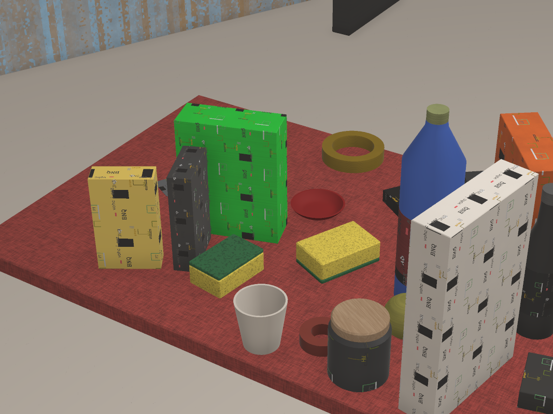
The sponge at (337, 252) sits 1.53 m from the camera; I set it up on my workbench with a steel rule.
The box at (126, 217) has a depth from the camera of 1.51 m.
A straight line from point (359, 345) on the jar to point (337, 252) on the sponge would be 0.26 m long.
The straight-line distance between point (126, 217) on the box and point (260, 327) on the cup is 0.28 m.
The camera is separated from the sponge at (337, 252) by 1.53 m.
